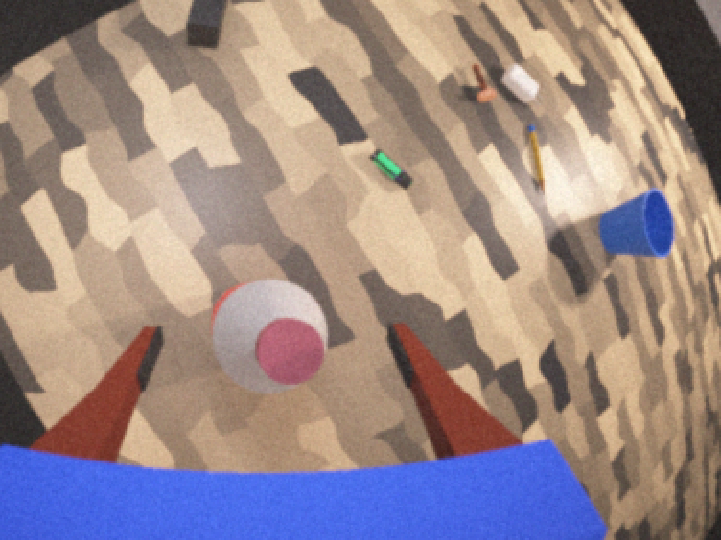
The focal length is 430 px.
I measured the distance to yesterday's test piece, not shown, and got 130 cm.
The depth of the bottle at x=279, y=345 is 18.3 cm.
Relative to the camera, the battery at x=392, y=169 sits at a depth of 42.5 cm.
